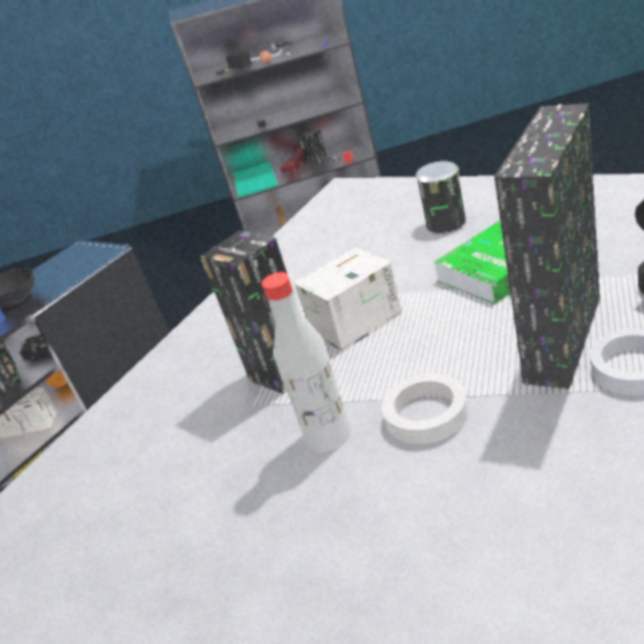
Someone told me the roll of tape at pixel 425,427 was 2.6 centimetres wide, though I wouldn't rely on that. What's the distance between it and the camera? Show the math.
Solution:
Actual size: about 10.3 cm
Opposite edges: (383, 417), (466, 400)
Apparent size = sqrt((466 - 383)^2 + (417 - 400)^2) = 85 px
Focal length: about 750 px
Distance = focal length * actual size / apparent size = 750 * 10.3 / 85 = 90.9 cm
